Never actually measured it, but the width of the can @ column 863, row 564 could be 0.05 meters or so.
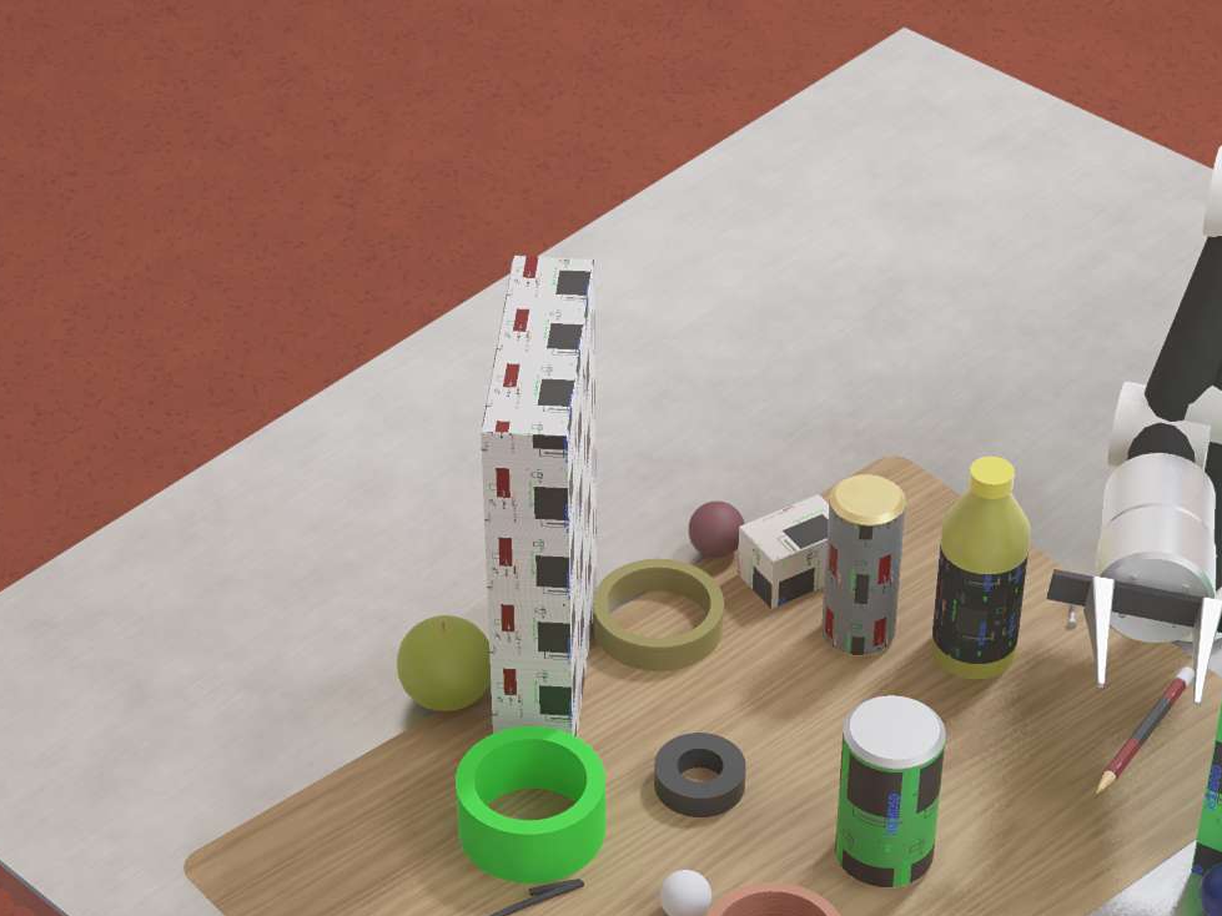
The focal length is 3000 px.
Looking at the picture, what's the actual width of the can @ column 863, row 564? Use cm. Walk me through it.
Depth ~ 211.1 cm
Edges: (825, 563), (899, 567)
Size in the image = sqrt((899 - 825)**2 + (567 - 563)**2) = 74 px
Real size = depth * size in the image / focal length = 211.1 * 74 / 3000 = 5.2 cm
